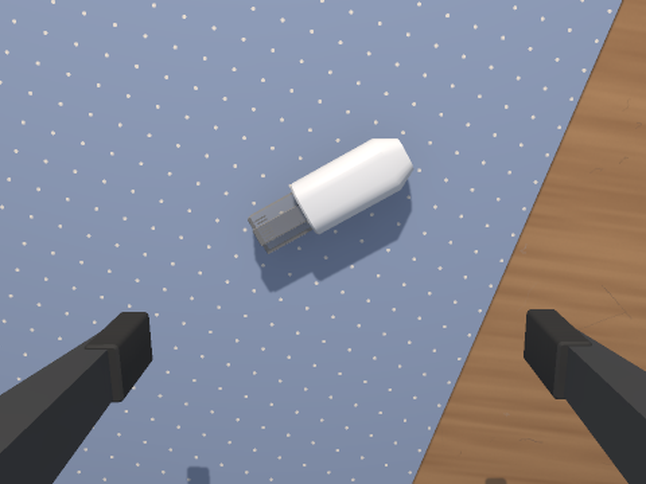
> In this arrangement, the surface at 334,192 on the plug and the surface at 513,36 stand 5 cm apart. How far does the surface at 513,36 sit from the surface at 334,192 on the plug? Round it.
5 cm
